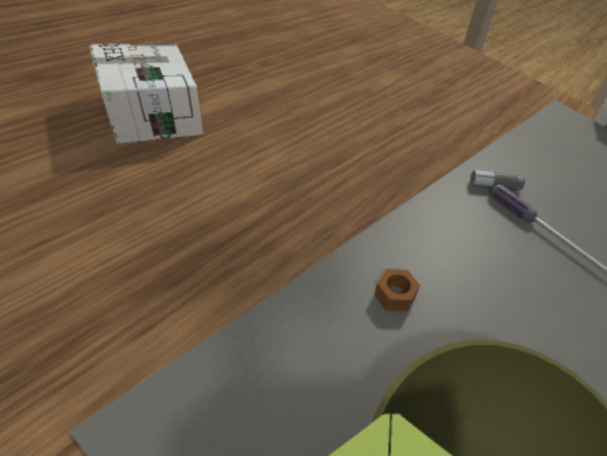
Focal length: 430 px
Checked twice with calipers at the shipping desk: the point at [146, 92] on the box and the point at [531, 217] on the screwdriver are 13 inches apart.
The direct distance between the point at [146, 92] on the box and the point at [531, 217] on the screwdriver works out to 13 inches.
